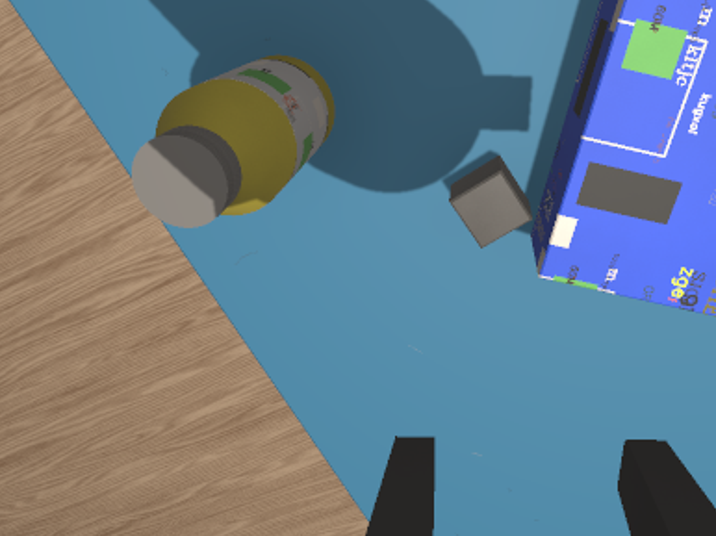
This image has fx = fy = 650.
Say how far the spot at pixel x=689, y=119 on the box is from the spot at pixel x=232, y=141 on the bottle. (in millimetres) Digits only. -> 170
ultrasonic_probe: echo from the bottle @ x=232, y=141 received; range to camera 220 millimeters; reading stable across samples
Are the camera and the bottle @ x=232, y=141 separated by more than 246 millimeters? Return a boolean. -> false
